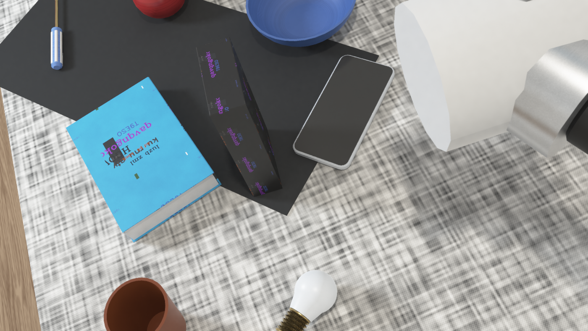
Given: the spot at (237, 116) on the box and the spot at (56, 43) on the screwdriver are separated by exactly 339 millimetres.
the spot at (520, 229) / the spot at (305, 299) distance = 186 millimetres.
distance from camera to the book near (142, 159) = 565 millimetres.
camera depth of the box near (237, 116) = 443 millimetres.
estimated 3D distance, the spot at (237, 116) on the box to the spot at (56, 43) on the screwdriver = 339 millimetres.
